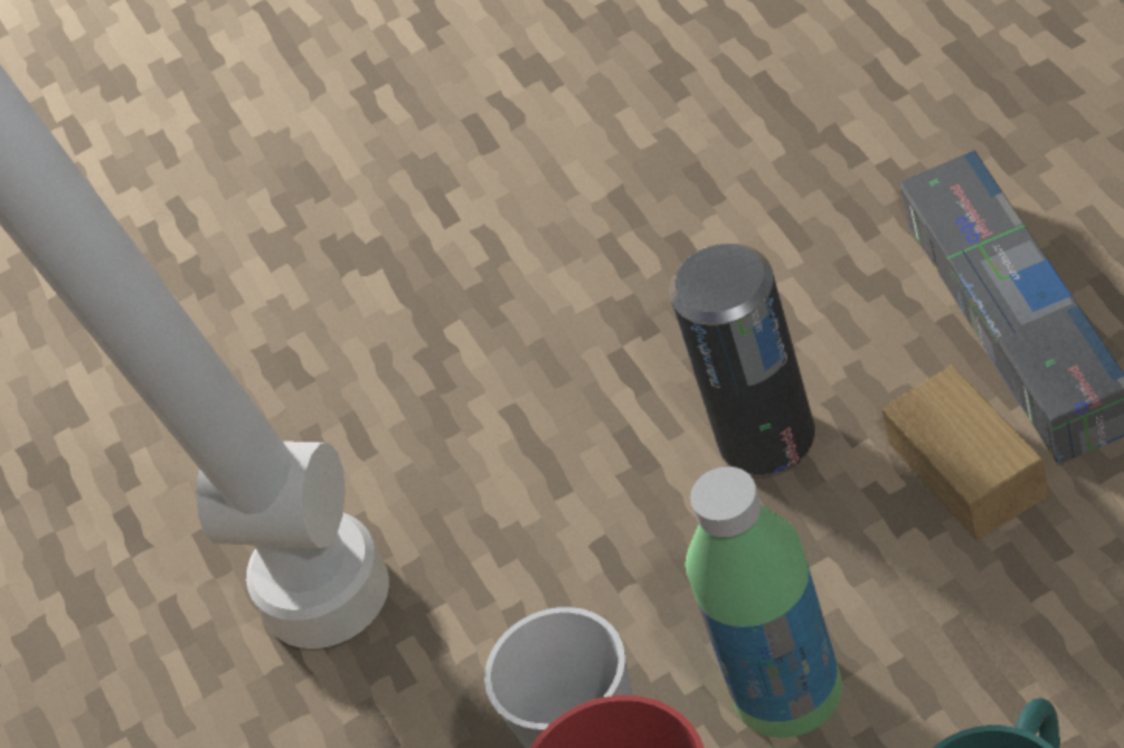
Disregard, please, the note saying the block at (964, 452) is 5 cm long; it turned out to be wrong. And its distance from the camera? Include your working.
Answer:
Actual span ≈ 8.6 cm
Opposite edges: (911, 391), (1021, 513)
Apparent span = sqrt((1021 - 911)^2 + (513 - 391)^2) = 164 px
Focal length ≈ 2660 px
Depth = focal length * actual span / apparent span = 2660 * 8.6 / 164 = 139.5 cm
